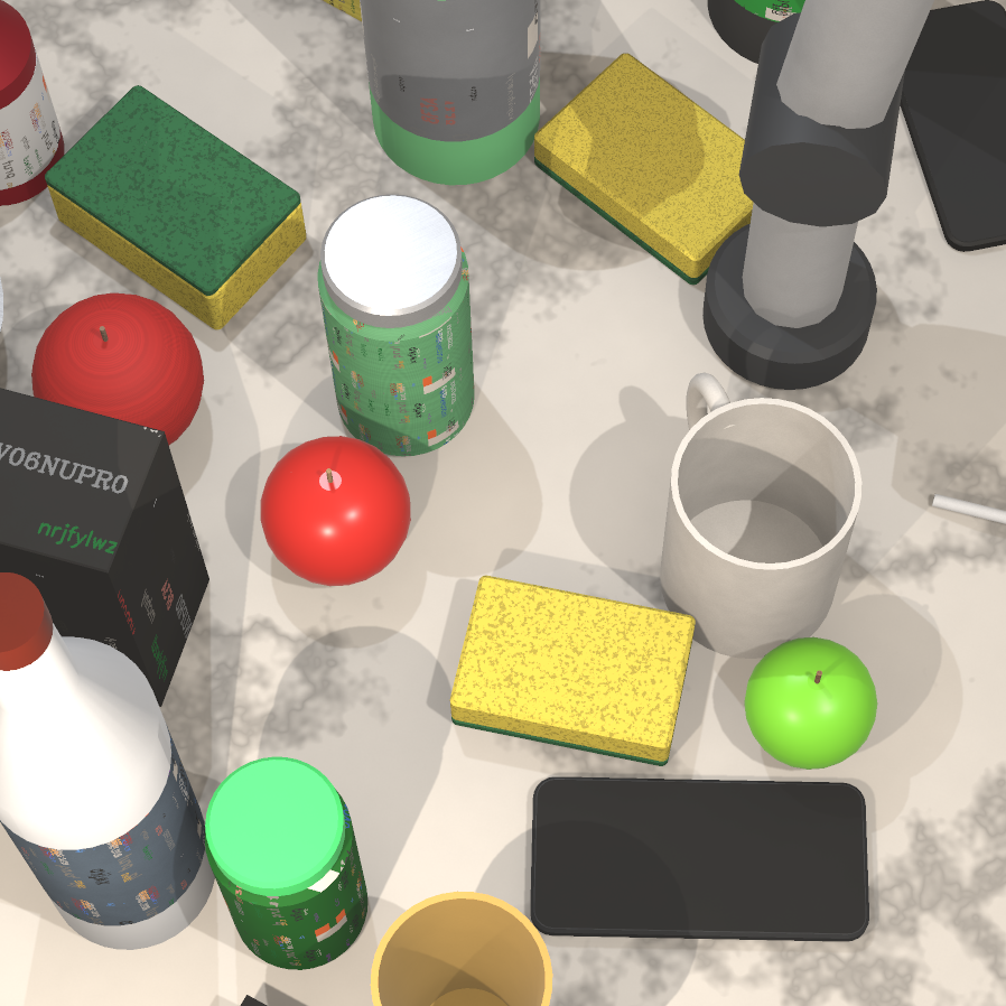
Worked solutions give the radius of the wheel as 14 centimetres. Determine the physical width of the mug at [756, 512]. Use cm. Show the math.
Depth ≈ 107.2 cm
Opposite edges: (668, 505), (849, 540)
Size in the image = sqrt((849 - 668)^2 + (540 - 505)^2) = 184 px
Focal length ≈ 2440 px
Physical size = depth * size in the image / focal length = 107.2 * 184 / 2440 = 8.1 cm
